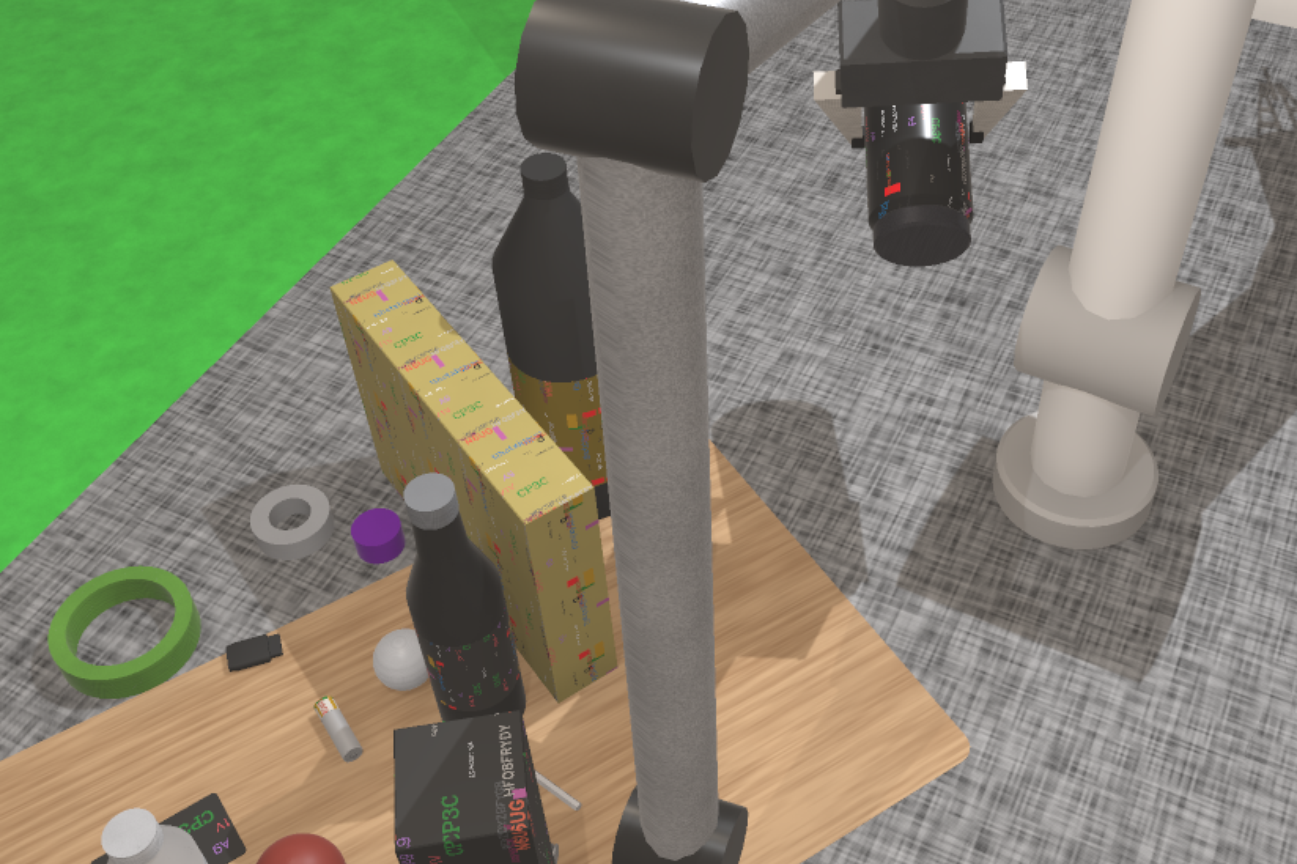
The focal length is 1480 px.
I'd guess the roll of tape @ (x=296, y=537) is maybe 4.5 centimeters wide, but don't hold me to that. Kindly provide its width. About 5.8 centimeters.
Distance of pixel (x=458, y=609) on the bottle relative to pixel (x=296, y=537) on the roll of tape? Roughly 26.5 centimeters in a straight line.
